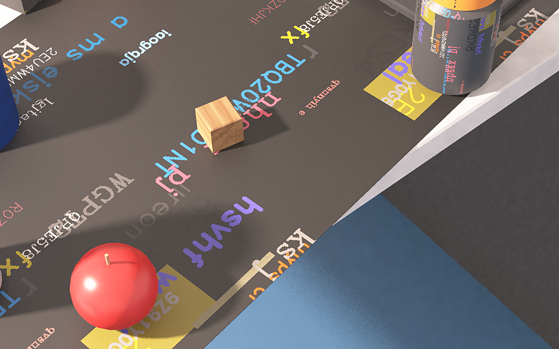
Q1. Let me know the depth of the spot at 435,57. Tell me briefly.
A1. I'd say 88.6 cm.

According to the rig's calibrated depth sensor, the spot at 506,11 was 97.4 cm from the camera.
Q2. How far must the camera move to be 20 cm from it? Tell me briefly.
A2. It works out to 77.4 cm.

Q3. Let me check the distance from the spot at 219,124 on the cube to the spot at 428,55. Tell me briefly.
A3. 17.5 cm

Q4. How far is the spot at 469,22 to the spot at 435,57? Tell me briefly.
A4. 4.8 cm

